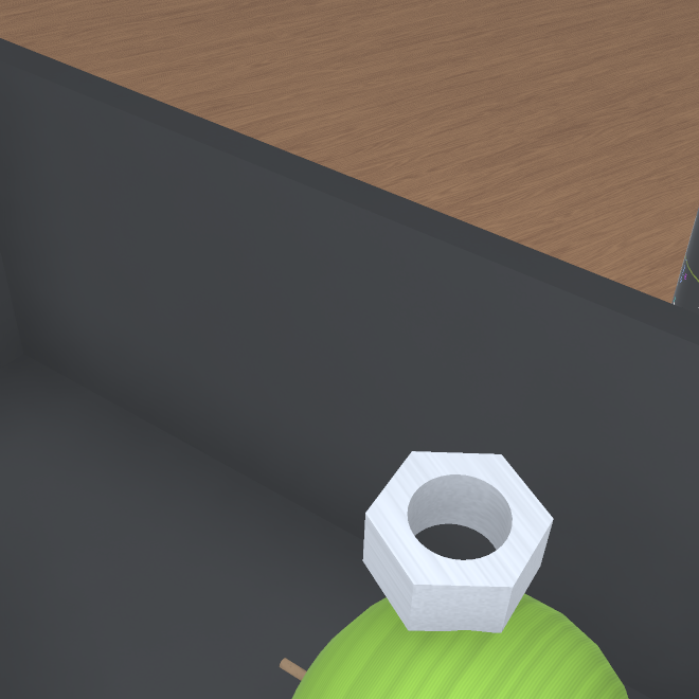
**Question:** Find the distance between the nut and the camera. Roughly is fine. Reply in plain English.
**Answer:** The range from the camera to the nut is 22 cm.

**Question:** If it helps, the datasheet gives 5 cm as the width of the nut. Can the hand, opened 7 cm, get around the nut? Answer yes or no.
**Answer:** Yes.

